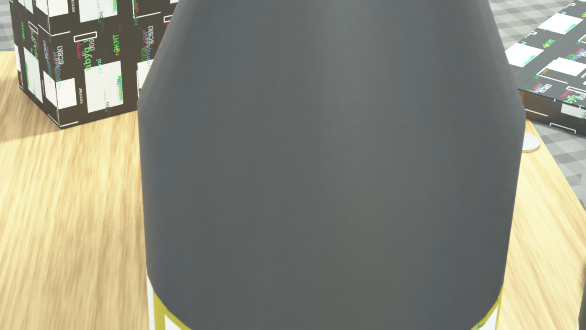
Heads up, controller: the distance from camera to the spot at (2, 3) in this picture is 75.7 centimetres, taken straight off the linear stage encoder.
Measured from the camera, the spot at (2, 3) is 75.7 centimetres away.
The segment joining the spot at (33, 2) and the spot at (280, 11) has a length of 42.4 centimetres.
